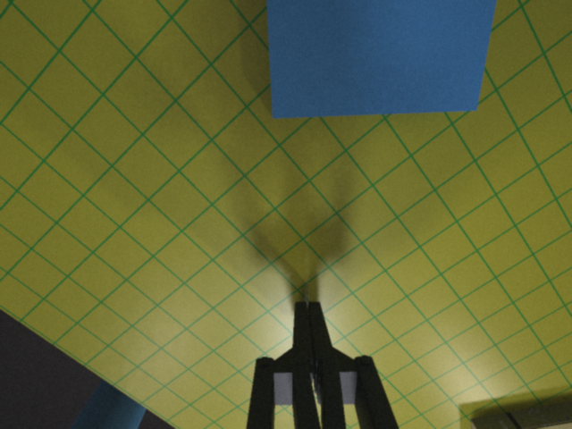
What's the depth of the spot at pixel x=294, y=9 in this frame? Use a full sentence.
The spot at pixel x=294, y=9 has a depth from the camera of 10.9 centimetres.

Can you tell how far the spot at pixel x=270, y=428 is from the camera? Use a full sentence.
The spot at pixel x=270, y=428 is at a depth of 9.7 centimetres.

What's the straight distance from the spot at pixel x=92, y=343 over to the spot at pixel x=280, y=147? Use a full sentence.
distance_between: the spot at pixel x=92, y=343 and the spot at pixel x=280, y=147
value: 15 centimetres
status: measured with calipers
In the real scene, the spot at pixel x=92, y=343 and the spot at pixel x=280, y=147 are separated by 15 centimetres, point to point.

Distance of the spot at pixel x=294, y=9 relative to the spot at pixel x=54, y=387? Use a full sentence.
The spot at pixel x=54, y=387 and the spot at pixel x=294, y=9 are 153.2 centimetres apart.

